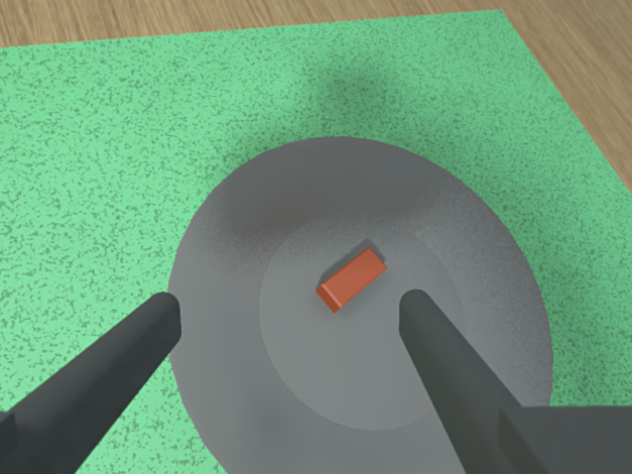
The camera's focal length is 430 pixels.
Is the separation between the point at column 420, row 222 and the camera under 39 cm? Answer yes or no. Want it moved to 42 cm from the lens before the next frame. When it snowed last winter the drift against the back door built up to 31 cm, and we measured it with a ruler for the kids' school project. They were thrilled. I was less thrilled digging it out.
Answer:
yes
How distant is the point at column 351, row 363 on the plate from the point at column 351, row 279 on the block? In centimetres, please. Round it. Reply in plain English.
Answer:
The straight-line distance between the point at column 351, row 279 on the block and the point at column 351, row 363 on the plate is 5 cm.
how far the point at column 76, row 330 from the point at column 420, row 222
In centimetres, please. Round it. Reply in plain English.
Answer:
The direct distance between the point at column 76, row 330 and the point at column 420, row 222 works out to 23 cm.
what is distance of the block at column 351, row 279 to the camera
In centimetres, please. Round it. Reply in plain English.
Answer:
Along the camera's viewing axis, the block at column 351, row 279 is 26 cm out.
